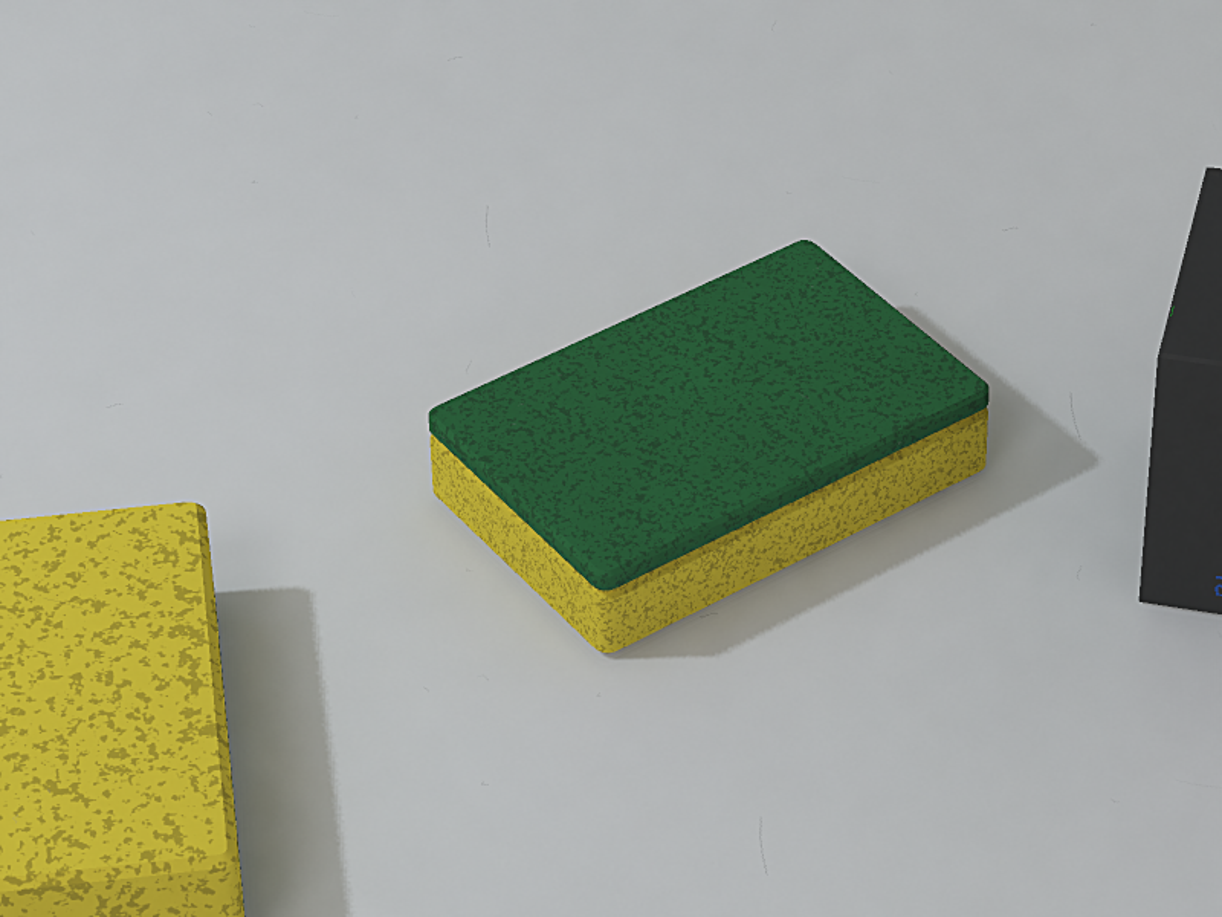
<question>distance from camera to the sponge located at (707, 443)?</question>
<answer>~99.7 cm</answer>
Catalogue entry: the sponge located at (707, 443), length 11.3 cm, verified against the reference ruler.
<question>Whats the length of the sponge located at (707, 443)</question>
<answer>11.3 cm</answer>
